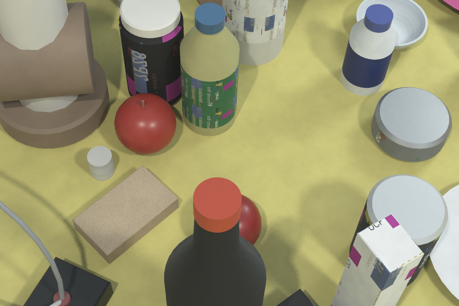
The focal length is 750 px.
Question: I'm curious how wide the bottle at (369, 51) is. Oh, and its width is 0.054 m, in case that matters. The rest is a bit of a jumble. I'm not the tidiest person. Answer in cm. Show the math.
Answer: Actual size ≈ 5.4 cm (from the question)
There's nothing to calculate: the width is 5.4 cm.
